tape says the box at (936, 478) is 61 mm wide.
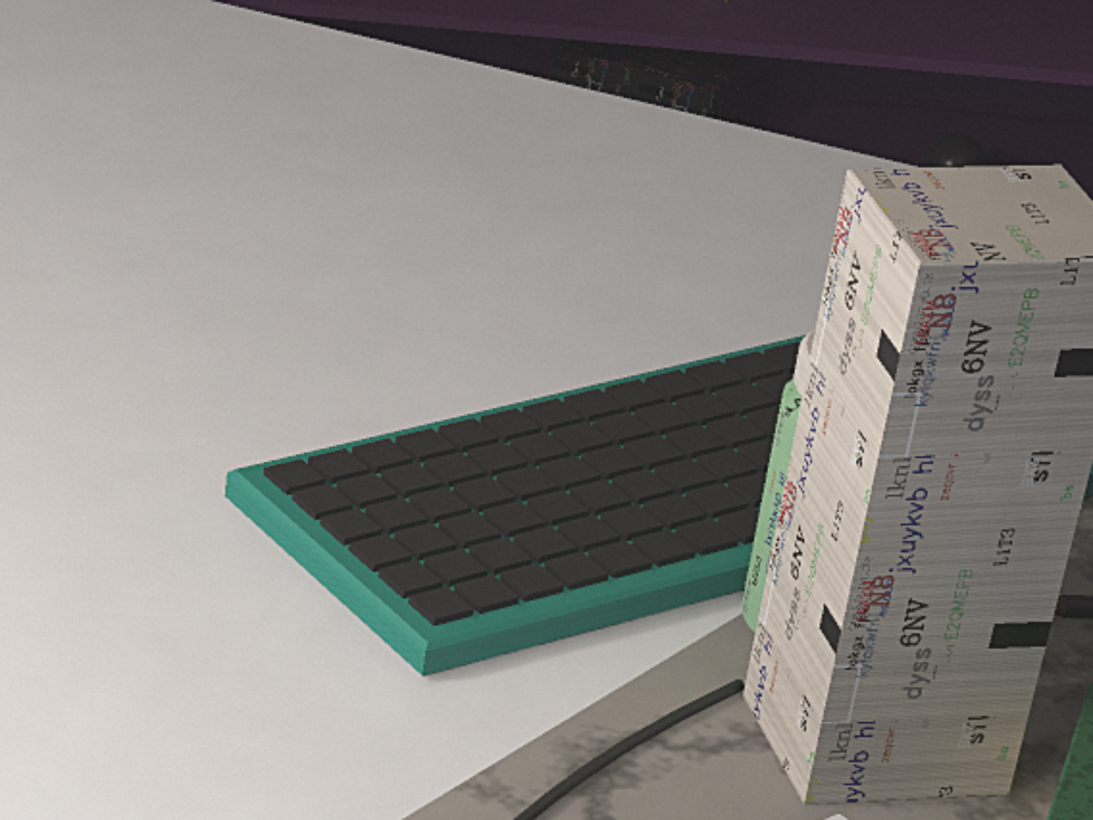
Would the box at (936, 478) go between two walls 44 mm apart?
No.

